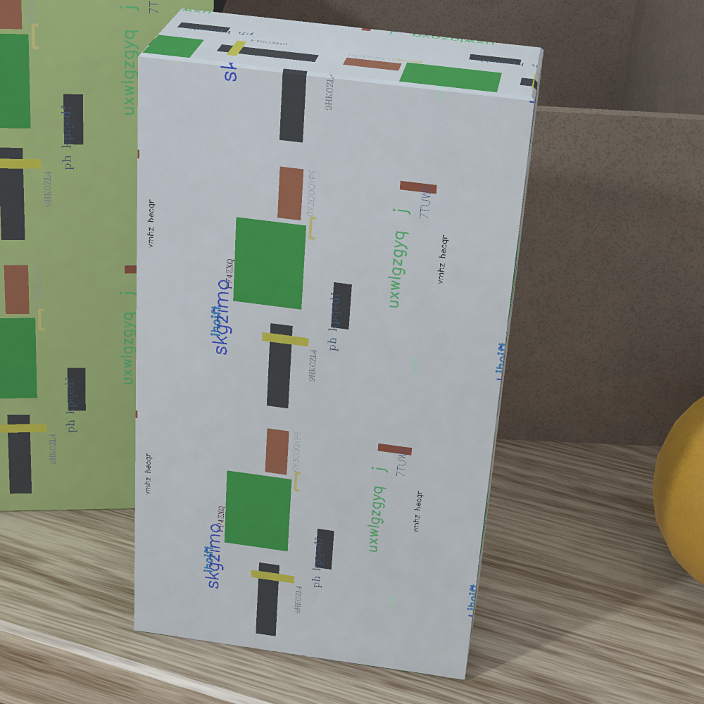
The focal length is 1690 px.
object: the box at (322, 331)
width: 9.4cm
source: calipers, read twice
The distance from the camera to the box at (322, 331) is 42.2cm.
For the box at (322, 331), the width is 9.4cm.
